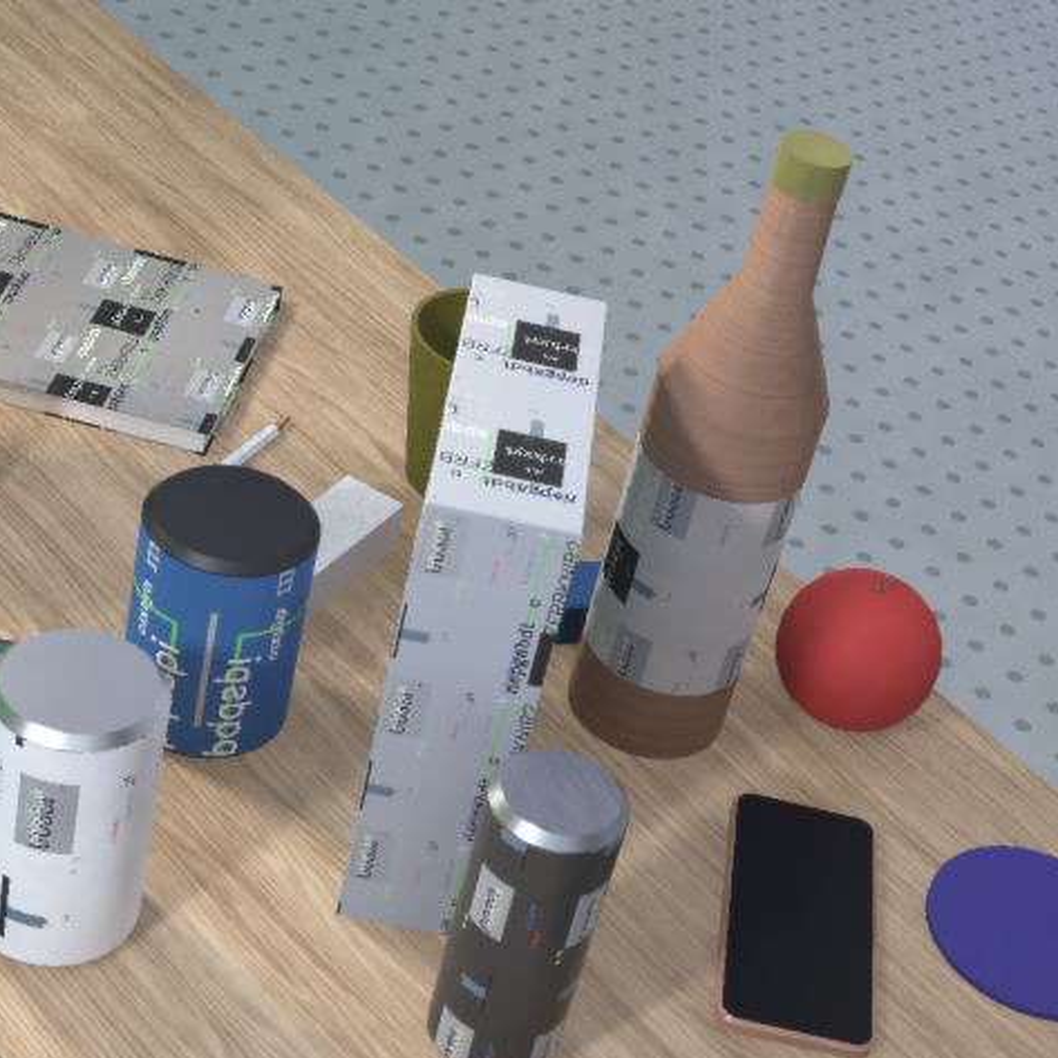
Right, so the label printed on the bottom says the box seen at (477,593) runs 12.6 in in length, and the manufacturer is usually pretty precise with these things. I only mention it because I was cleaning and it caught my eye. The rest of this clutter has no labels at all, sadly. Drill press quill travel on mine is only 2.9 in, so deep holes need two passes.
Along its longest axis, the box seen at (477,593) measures 12.6 in.
